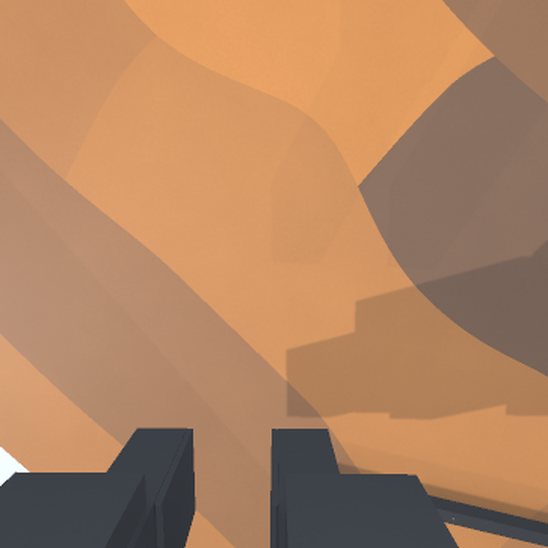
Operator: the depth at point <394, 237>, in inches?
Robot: 5.7 inches
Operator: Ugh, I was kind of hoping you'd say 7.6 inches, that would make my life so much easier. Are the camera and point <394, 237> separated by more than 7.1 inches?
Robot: no
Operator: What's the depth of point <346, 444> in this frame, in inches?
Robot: 5.9 inches
